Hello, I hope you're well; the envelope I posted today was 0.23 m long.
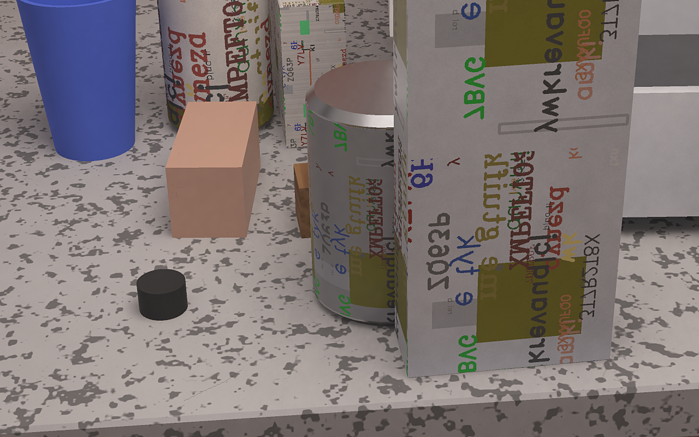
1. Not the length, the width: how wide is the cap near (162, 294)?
0.023 m
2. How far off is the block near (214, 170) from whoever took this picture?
0.684 m
